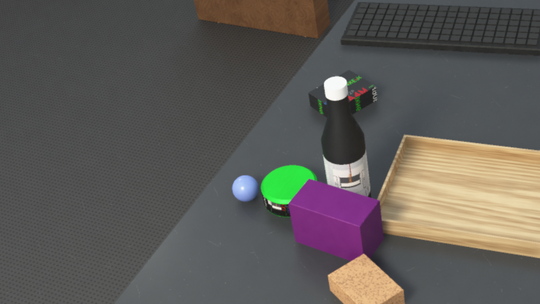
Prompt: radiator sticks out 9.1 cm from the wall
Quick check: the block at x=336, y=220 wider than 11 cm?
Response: No.

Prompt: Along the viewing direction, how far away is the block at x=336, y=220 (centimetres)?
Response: 124.3 cm.

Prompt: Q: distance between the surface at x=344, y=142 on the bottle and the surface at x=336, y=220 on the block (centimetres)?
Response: 10.6 cm.

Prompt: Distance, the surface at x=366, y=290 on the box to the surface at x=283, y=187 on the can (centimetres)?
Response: 23.9 cm.

